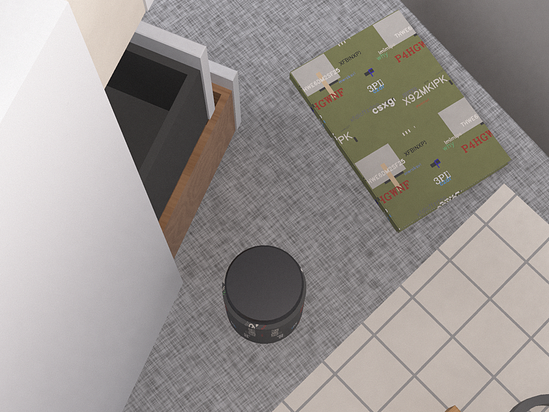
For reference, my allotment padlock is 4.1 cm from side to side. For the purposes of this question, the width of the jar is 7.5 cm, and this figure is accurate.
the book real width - 14.4 cm
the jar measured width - 7.5 cm
